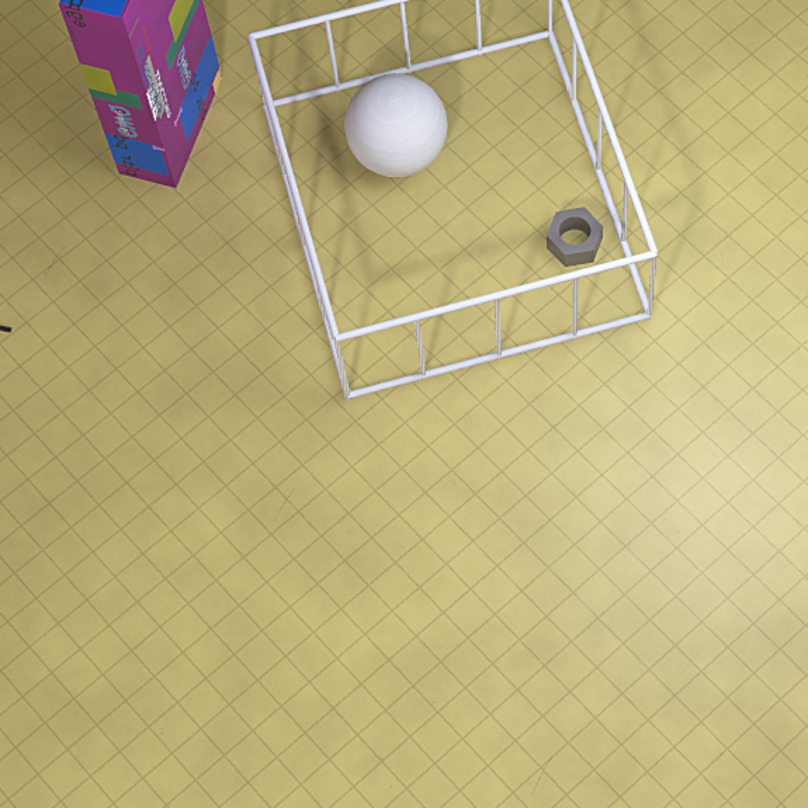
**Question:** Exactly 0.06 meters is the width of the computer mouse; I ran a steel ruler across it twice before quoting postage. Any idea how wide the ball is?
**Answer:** 0.07 meters.

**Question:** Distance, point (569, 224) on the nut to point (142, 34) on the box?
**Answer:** 0.3 meters.

